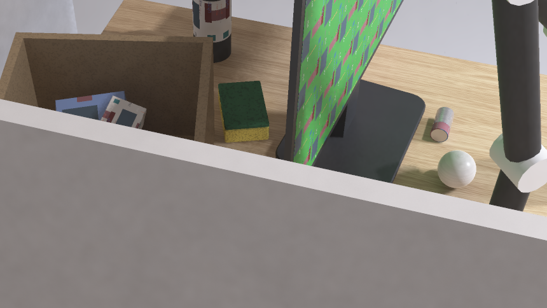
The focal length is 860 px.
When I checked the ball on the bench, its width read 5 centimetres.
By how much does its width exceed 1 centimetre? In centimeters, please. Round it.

4

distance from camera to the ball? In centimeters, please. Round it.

115

